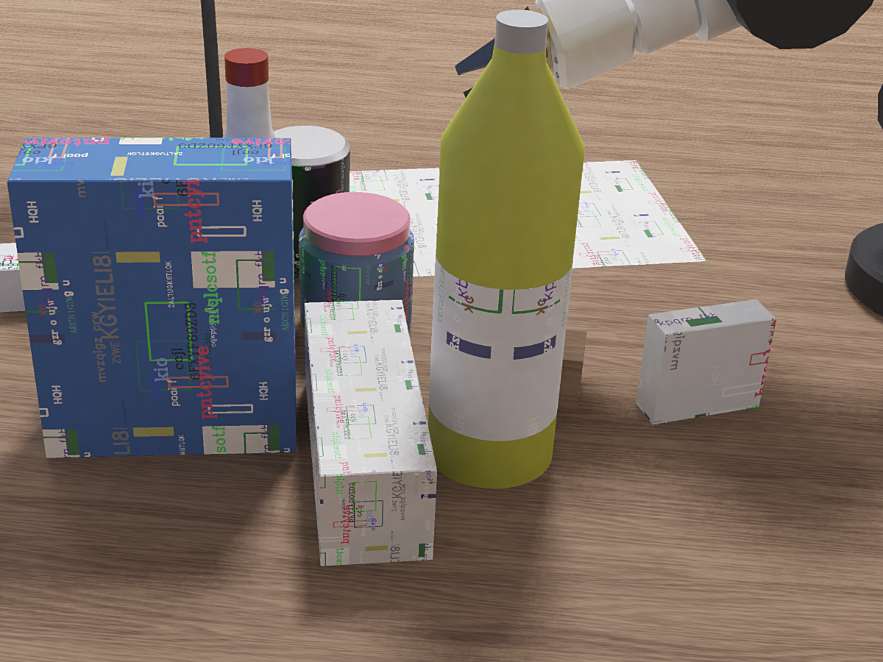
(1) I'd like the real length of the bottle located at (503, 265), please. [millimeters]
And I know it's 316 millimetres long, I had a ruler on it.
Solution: 316 millimetres end to end.
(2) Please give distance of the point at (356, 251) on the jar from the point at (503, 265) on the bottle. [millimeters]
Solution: 209 millimetres
